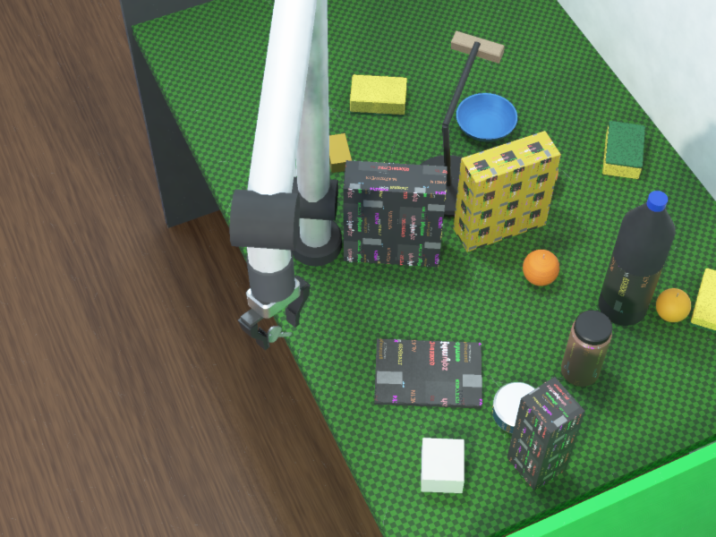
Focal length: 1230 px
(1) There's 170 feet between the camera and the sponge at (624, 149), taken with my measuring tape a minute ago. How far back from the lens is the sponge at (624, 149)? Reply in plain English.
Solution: 170 feet can't be right. It looks like about 7.8 feet.
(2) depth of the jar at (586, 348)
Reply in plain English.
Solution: 6.6 feet.
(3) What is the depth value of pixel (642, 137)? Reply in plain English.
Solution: Pixel (642, 137) sits about 7.8 feet away.
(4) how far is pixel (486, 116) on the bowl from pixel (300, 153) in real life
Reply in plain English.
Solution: Close to 1.8 feet.
